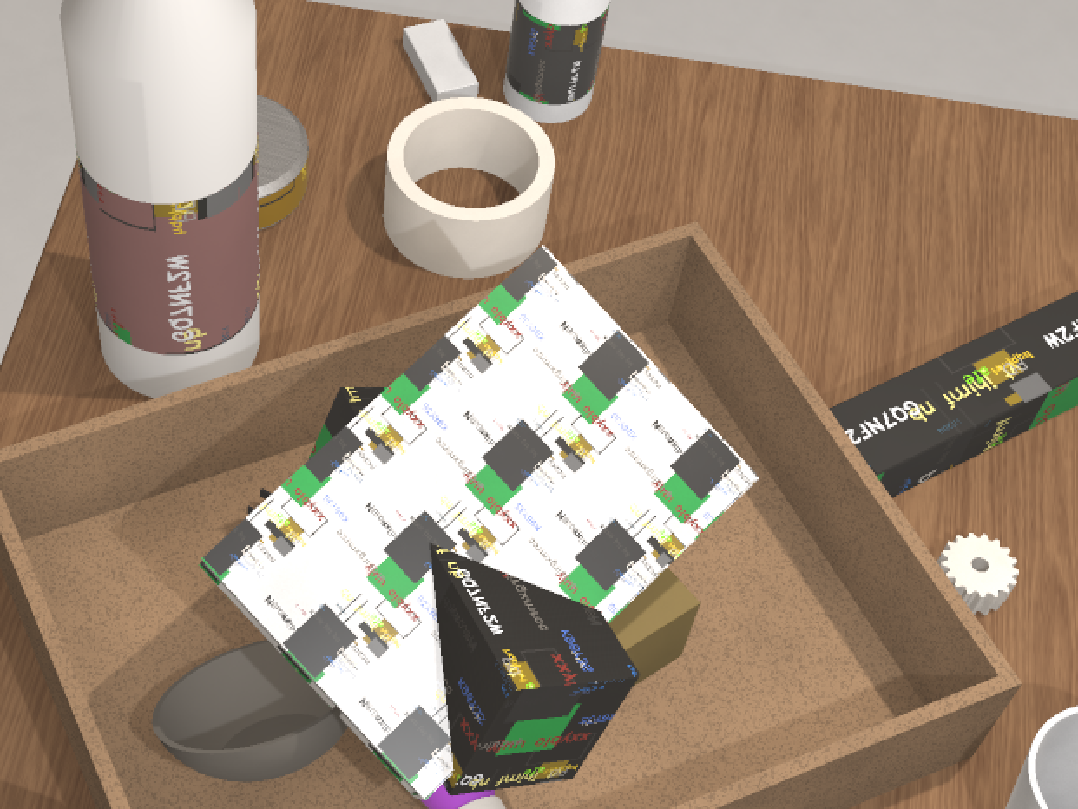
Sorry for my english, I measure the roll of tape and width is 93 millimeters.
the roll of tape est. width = 93 millimeters.
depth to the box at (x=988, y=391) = 1023 millimeters.
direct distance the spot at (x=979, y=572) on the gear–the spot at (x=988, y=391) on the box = 100 millimeters.
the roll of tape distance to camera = 1140 millimeters.
